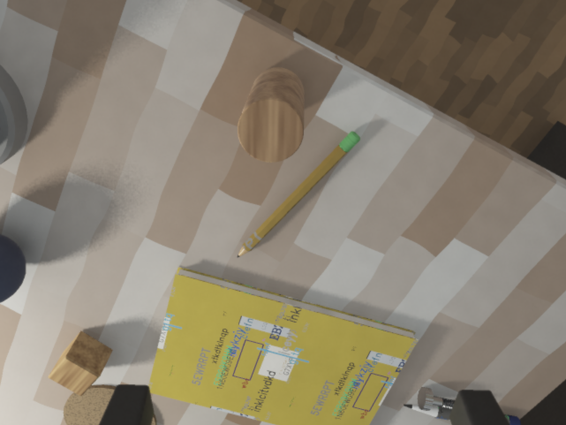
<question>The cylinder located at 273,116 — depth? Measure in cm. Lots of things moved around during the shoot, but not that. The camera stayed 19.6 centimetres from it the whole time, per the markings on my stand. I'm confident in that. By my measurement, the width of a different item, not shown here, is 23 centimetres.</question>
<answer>19.6 centimetres</answer>
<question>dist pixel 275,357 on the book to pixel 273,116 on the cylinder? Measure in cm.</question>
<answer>19 centimetres</answer>
